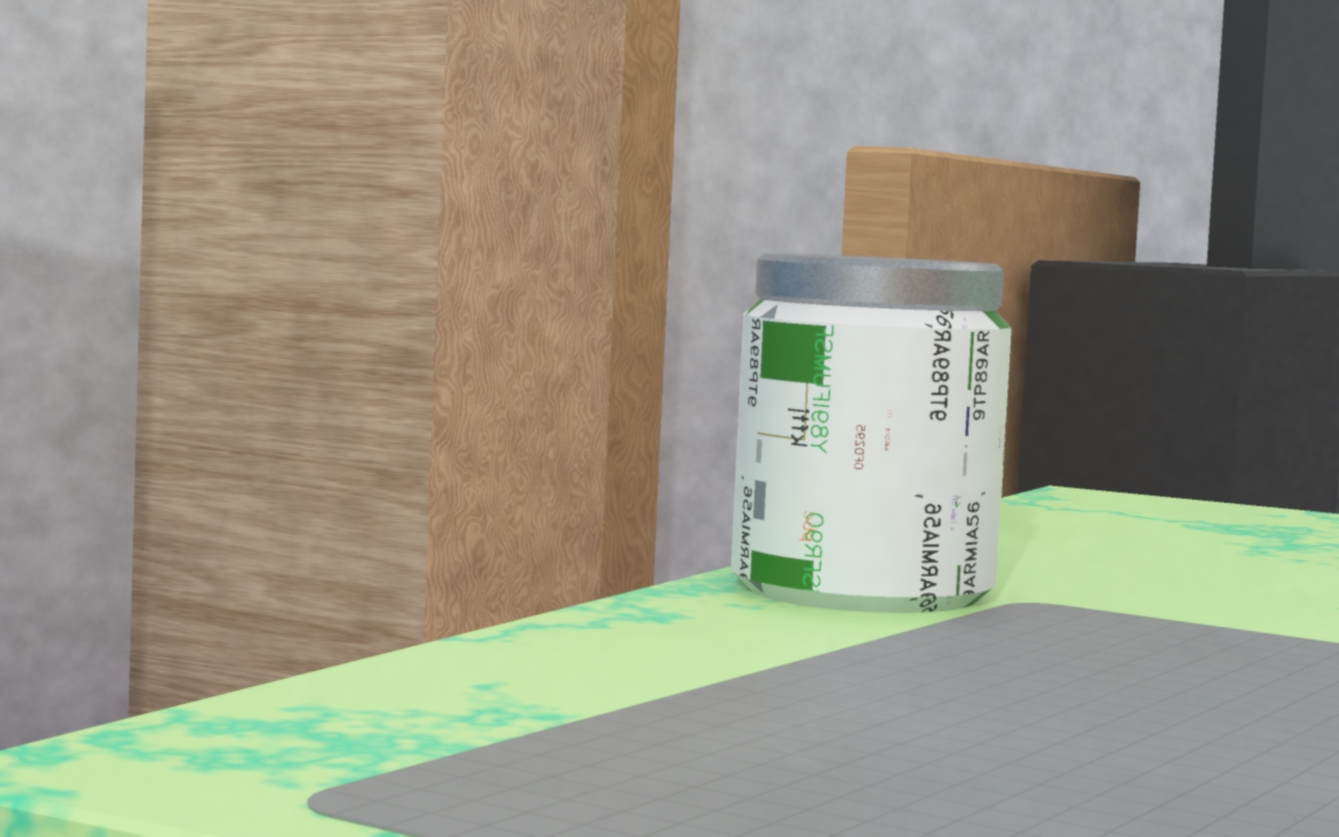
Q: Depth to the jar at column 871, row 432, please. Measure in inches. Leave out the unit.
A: 28.3
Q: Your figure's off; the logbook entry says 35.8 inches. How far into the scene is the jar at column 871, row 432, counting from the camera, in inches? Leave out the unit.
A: 35.8
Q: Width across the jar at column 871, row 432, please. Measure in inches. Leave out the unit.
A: 4.2
